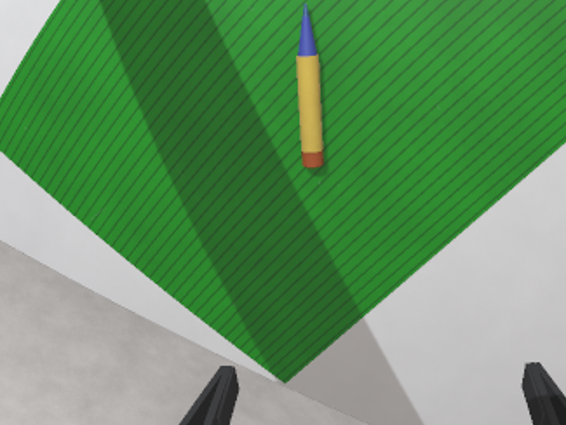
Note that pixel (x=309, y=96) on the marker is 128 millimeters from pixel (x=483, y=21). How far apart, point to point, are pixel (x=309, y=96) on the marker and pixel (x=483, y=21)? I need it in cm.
12.8 cm
